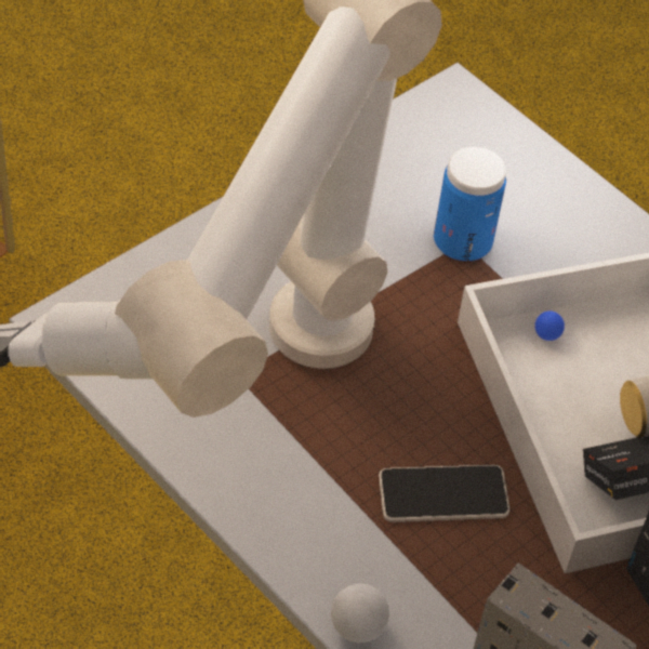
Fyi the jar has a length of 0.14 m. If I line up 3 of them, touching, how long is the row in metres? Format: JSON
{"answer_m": 0.42}
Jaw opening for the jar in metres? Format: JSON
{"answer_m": 0.07}
